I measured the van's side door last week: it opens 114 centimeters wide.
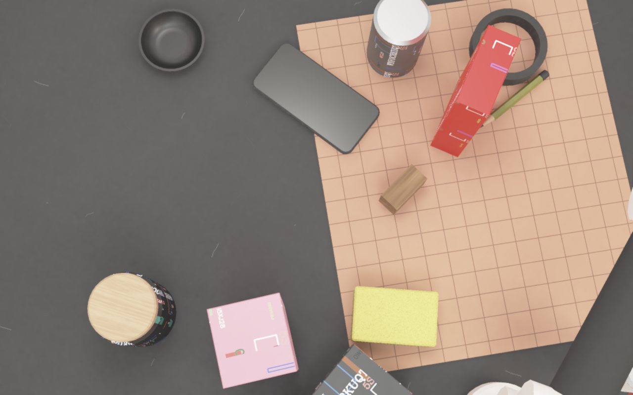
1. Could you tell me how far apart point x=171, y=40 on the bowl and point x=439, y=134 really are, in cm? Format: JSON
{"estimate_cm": 36}
